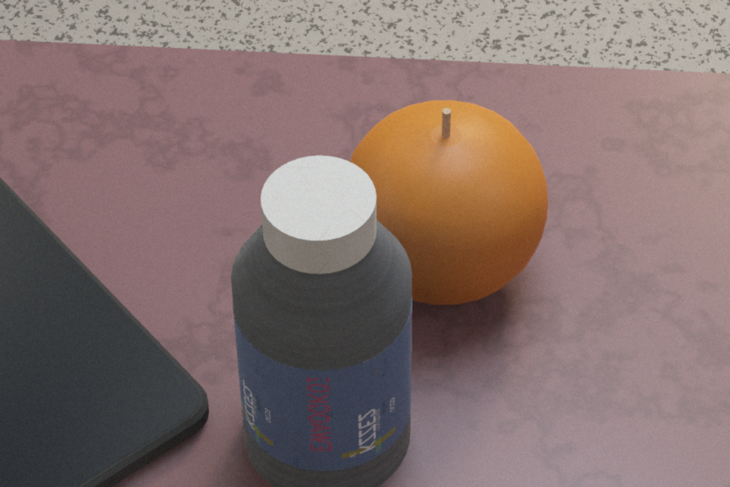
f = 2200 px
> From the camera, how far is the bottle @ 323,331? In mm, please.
around 578 mm
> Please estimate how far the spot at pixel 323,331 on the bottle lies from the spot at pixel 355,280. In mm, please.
around 16 mm
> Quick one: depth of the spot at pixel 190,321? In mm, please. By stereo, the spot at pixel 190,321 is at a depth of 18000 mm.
I think there's been a mix-up: it looks like 677 mm, not 18000 mm.
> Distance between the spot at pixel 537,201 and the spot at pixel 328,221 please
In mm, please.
around 106 mm
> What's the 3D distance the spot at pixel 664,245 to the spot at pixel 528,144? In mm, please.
around 64 mm
